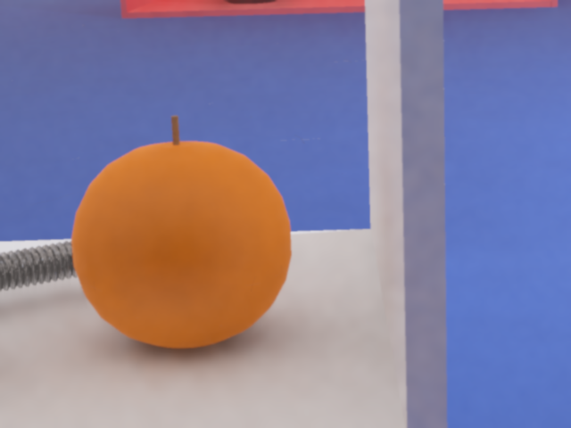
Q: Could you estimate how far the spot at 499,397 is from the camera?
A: Around 43.8 cm
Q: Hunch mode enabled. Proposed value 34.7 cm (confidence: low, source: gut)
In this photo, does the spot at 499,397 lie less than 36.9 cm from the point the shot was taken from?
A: No
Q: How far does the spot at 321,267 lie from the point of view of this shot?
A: Around 55.1 cm
